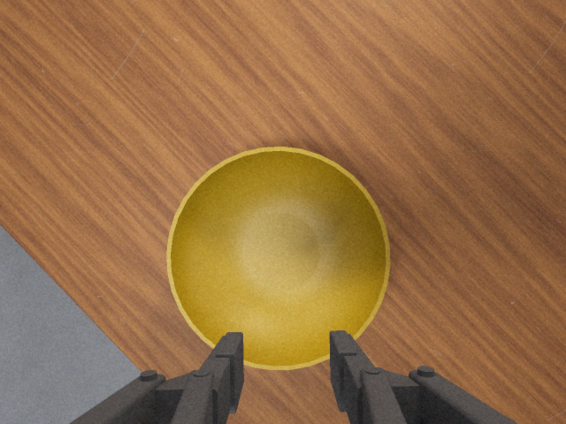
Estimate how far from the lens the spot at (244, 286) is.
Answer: 312 mm
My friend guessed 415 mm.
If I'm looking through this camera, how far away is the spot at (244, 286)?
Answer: 312 mm
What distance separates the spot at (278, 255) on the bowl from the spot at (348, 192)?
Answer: 78 mm
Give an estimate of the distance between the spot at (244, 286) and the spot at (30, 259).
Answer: 985 mm
